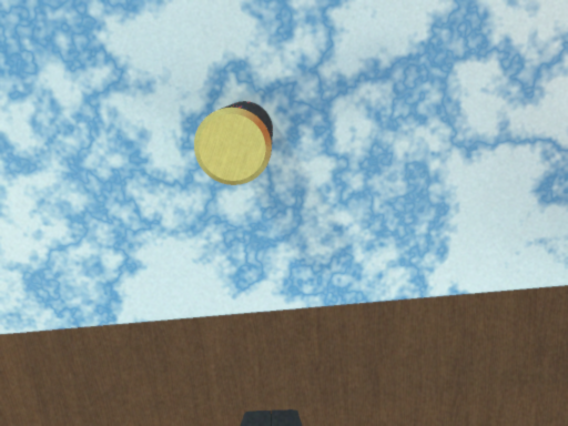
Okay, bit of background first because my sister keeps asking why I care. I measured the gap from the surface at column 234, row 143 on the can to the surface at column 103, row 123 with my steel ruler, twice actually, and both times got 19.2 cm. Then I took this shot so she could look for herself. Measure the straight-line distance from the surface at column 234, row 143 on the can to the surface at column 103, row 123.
19.2 cm
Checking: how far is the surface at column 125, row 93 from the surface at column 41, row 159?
Roughly 10.8 cm
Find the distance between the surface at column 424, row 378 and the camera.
Roughly 126.1 cm
